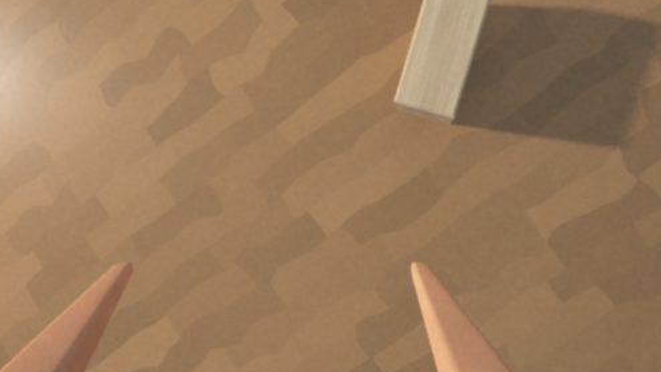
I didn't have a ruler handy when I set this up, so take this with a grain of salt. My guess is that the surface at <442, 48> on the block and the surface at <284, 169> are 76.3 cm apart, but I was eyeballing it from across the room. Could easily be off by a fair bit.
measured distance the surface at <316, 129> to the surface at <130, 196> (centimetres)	12.4
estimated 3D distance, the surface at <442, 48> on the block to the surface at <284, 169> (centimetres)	11.5
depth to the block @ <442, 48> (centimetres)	24.8
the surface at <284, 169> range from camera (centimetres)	31
